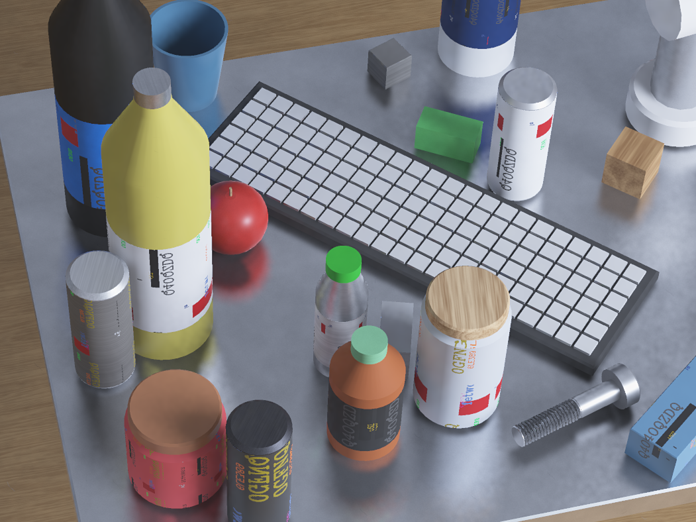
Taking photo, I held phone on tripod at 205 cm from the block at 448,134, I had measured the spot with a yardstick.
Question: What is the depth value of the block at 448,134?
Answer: 205 cm

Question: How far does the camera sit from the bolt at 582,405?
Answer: 187 cm

